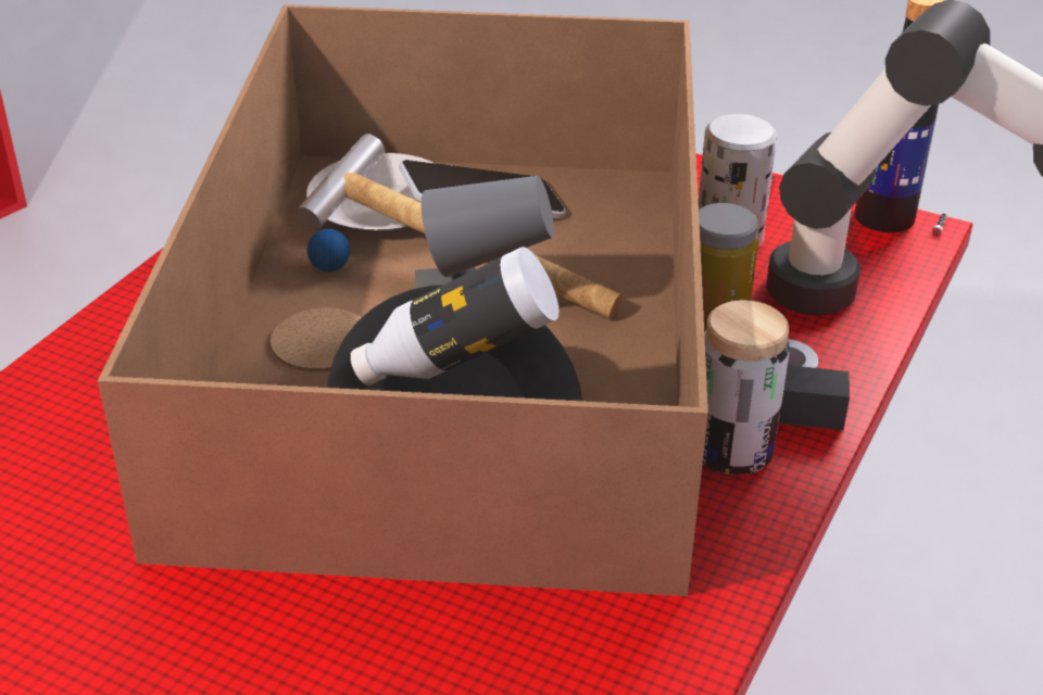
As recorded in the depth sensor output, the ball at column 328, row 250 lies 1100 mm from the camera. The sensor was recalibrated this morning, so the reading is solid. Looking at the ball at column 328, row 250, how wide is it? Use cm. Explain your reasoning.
Distance ≈ 110.0 cm (your figure)
Endpoints: (308, 250), (349, 250)
Span in the image = 349 − 308 = 41 px
Focal length ≈ 1450 px
Physical span = distance × span in the image ÷ focal length = 110.0 × 41 ÷ 1450 = 3.1 cm
